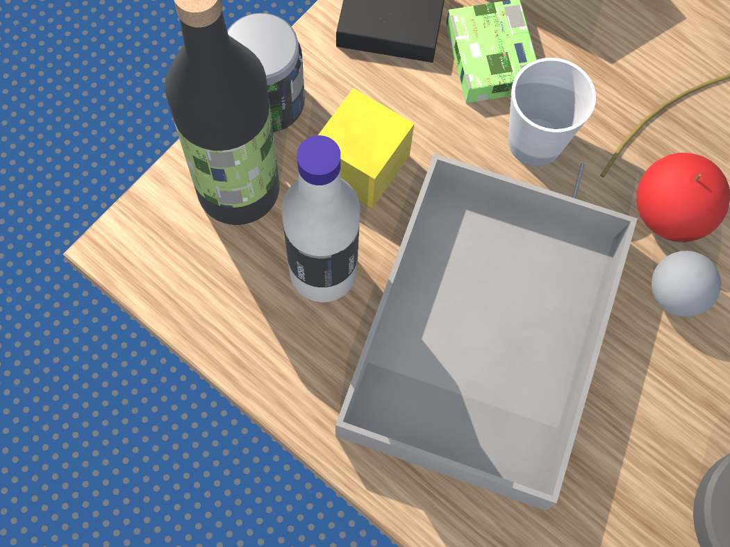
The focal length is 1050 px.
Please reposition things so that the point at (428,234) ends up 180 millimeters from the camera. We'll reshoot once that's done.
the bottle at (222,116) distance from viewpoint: 760 millimeters
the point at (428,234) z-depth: 940 millimeters
